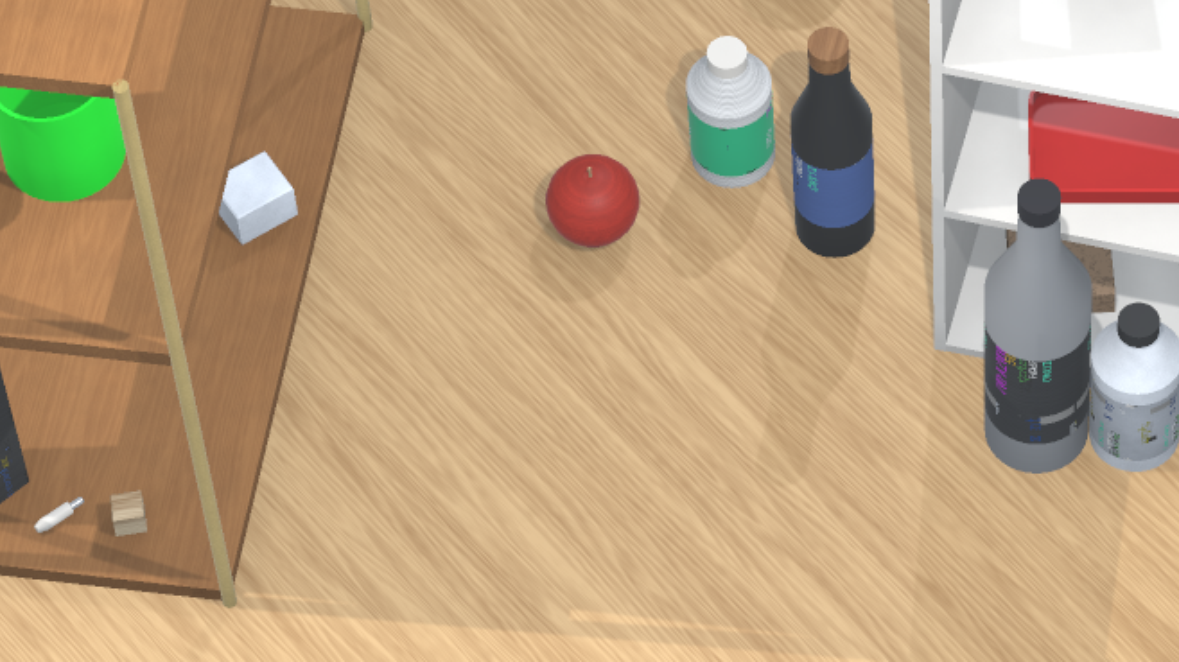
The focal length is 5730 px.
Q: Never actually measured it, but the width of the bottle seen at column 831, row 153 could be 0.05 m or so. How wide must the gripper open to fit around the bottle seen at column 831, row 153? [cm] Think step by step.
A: Distance ≈ 418.3 cm
Edges: (791, 144), (872, 140)
Span in the image = √((872 − 791)² + (144 − 140)²) = 81 px
Real span = distance × span in the image ÷ focal length = 418.3 × 81 ÷ 5730 = 5.9 cm
